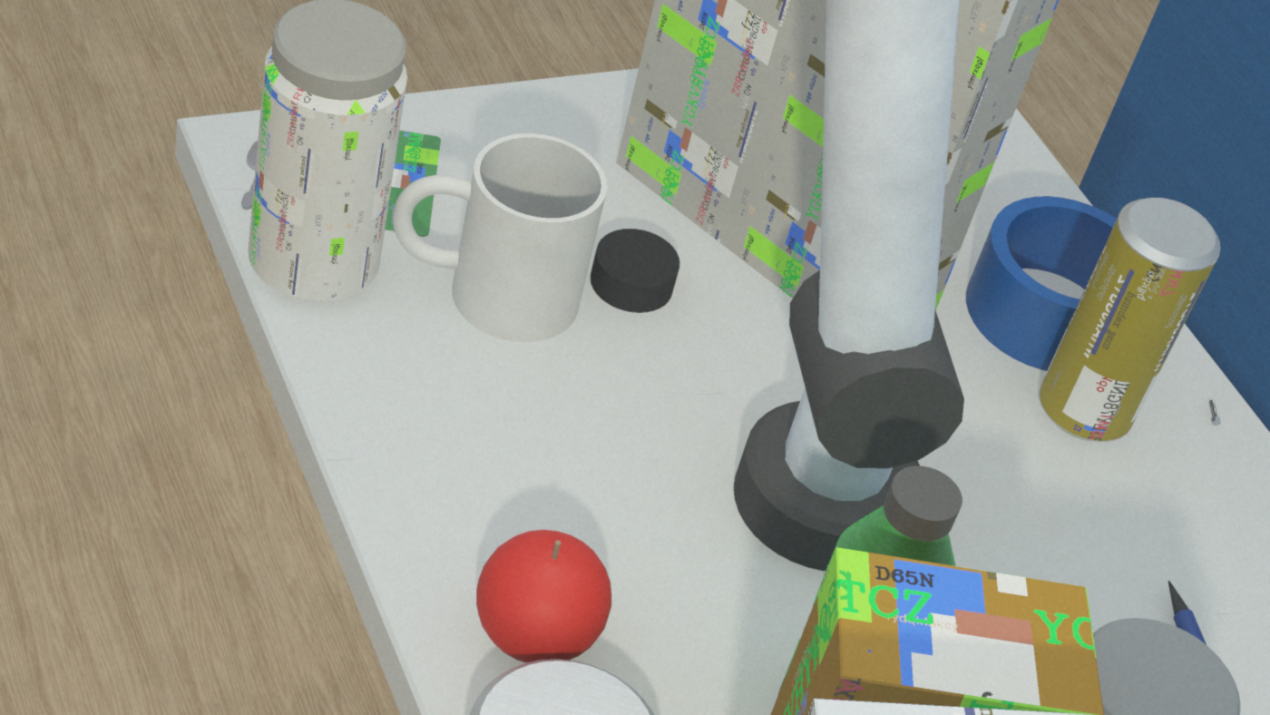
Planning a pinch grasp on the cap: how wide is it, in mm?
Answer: about 45 mm
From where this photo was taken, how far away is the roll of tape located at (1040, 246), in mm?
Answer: about 1248 mm
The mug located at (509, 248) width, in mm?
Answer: about 103 mm
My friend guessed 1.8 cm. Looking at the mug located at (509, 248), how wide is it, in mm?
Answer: about 103 mm
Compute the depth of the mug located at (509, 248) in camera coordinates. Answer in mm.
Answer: about 1094 mm
